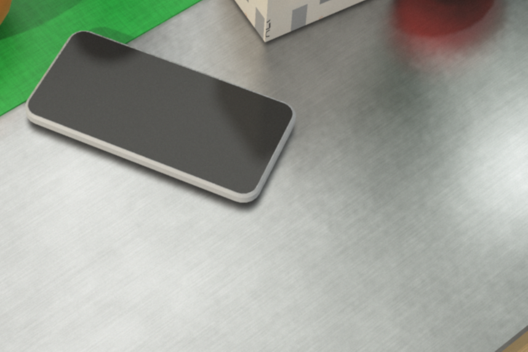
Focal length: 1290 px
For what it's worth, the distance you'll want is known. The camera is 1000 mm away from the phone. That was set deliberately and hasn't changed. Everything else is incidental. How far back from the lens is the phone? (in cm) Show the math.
Depth ≈ 100.0 cm, as given
No estimate is needed, so the answer is 100.0 cm.
